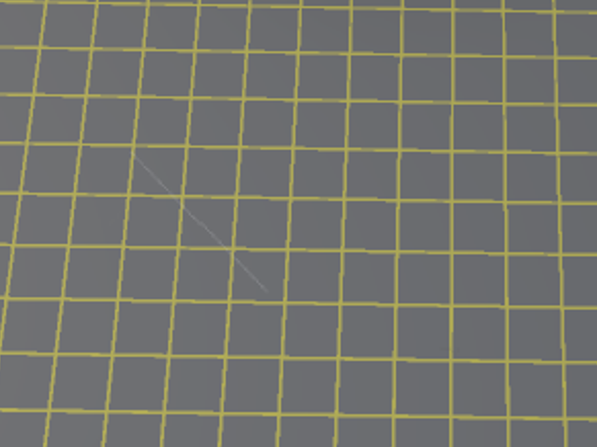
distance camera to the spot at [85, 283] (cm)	20.3
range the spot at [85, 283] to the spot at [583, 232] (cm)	10.1
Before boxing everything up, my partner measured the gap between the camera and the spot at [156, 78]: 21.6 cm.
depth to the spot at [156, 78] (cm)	21.6
